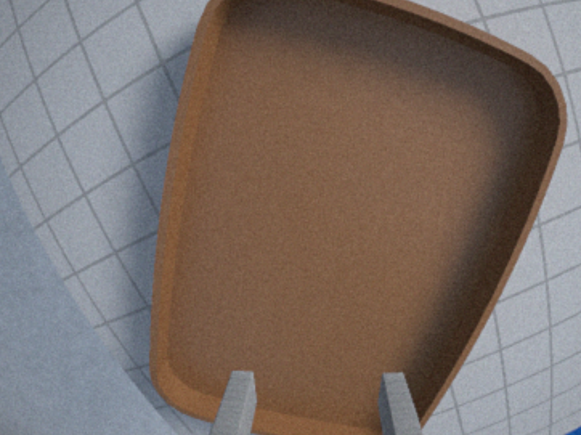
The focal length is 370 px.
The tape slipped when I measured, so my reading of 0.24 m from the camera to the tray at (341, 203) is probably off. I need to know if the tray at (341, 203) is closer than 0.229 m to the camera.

yes

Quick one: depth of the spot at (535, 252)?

roughly 0.197 m

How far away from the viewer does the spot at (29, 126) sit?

roughly 0.198 m

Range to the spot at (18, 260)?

roughly 1.3 m

